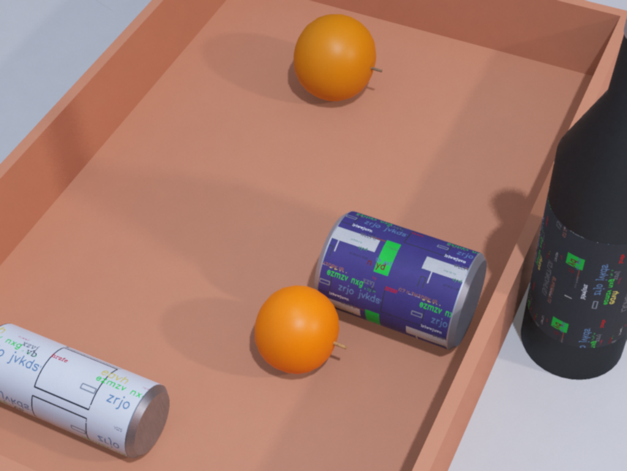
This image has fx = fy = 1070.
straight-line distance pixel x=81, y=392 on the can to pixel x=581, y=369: 35.2 cm
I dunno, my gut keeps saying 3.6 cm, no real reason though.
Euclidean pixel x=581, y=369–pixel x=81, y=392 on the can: 35.2 cm
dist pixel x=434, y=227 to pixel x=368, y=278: 13.3 cm
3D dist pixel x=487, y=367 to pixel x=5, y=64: 56.2 cm
